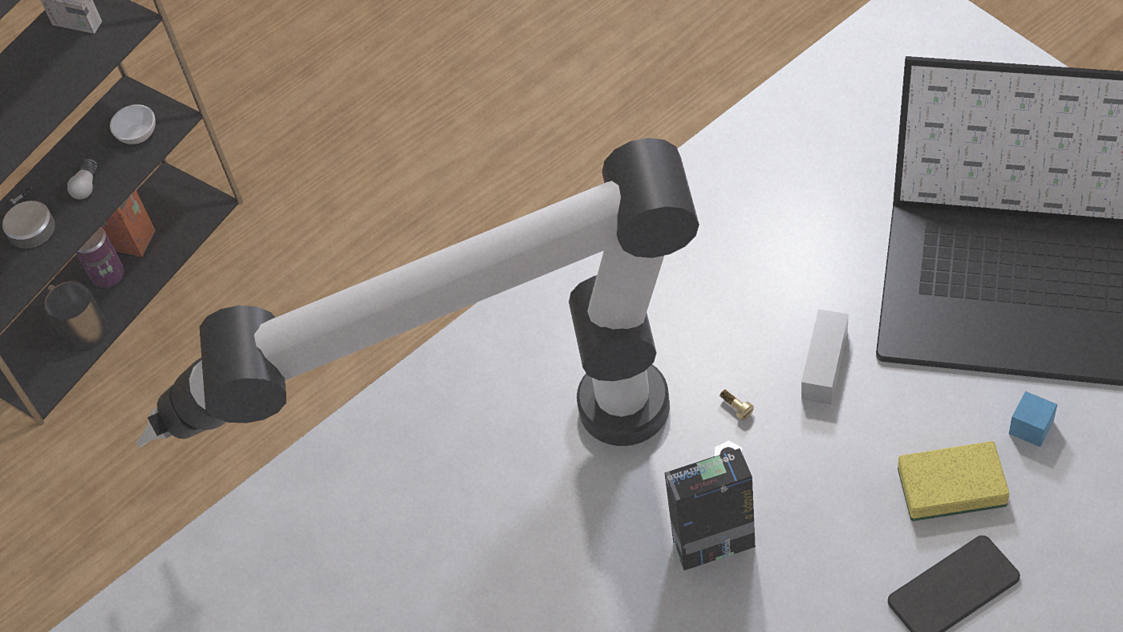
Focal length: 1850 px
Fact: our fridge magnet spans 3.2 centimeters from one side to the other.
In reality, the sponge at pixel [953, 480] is 8 centimeters wide.
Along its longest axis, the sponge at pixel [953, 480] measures 12 centimeters.
